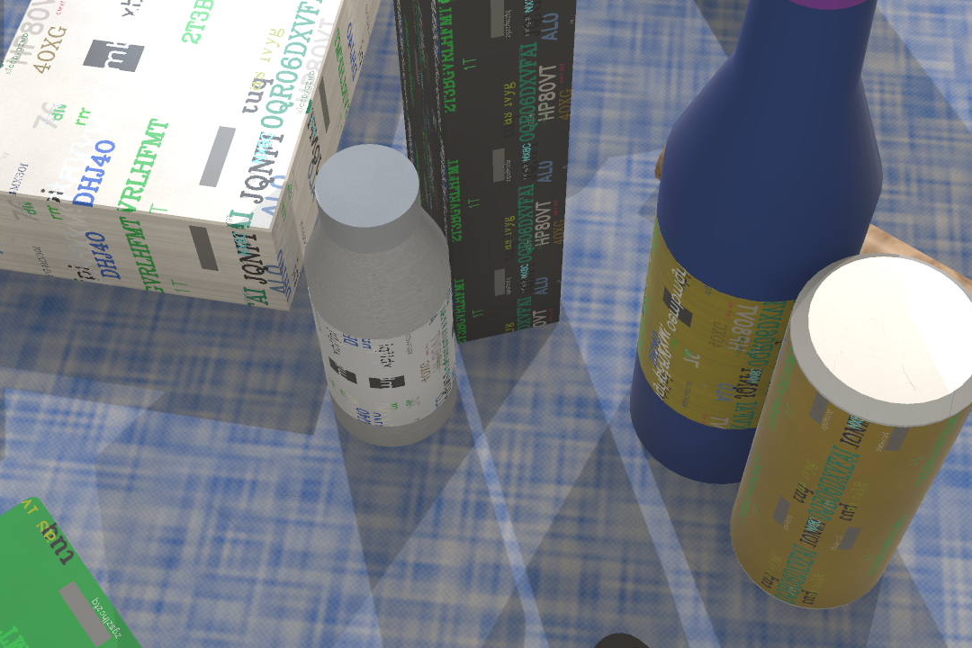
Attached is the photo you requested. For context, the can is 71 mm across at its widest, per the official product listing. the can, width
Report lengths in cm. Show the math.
Physical size ≈ 7.1 cm, as given
No estimate is needed, so the answer is 7.1 cm.
